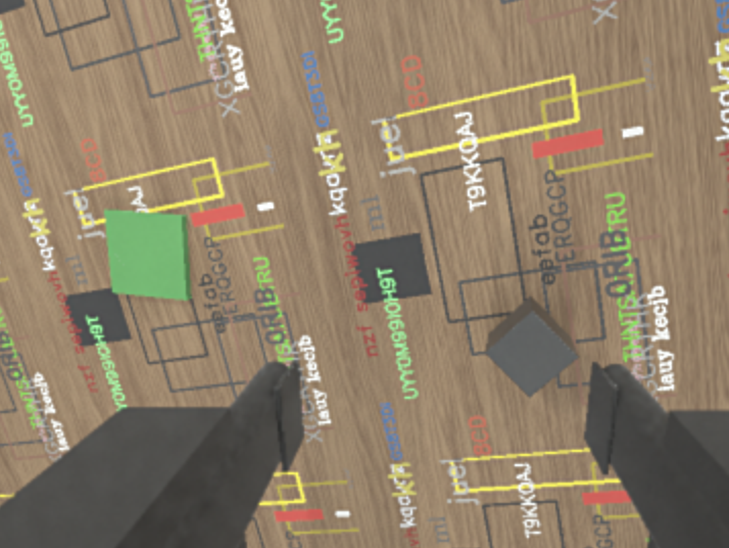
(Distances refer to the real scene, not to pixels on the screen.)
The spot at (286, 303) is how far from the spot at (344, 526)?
The Euclidean distance from the spot at (344, 526) to the spot at (286, 303) measures 15.9 cm.

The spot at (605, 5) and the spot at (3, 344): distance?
Straight-line distance, the spot at (605, 5) to the spot at (3, 344): 44.5 cm.

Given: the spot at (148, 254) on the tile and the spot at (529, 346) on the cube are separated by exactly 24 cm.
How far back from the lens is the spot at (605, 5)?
Relative to the camera, the spot at (605, 5) sits at a depth of 21.4 cm.

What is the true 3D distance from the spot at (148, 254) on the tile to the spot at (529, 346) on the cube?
The distance from the spot at (148, 254) on the tile to the spot at (529, 346) on the cube is 24 cm.

